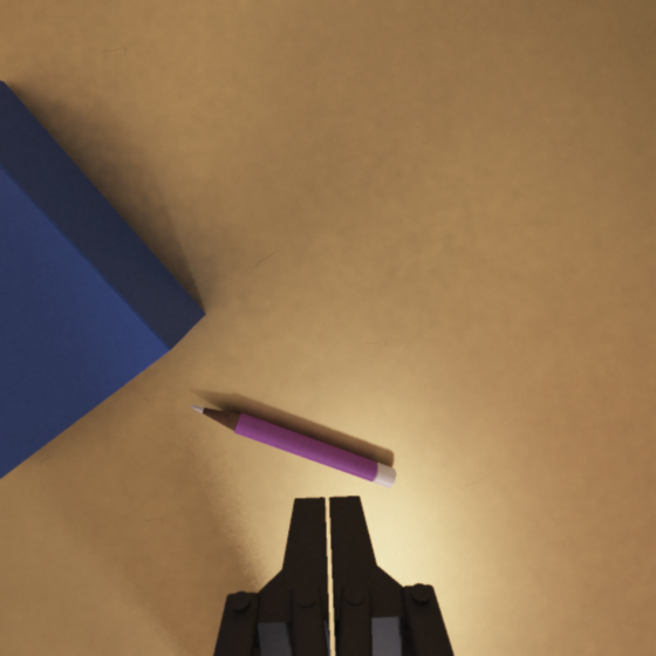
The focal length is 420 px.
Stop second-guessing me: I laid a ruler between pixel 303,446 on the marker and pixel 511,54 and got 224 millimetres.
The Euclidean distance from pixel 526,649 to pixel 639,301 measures 270 millimetres.
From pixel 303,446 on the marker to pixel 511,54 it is 224 millimetres.
